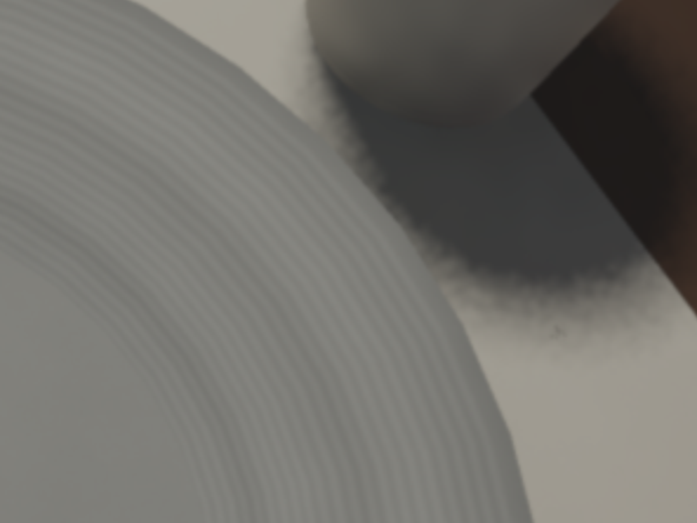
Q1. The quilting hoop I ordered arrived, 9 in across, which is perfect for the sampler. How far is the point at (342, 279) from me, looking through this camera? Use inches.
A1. 9 in

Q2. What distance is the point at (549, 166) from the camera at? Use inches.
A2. 11 in

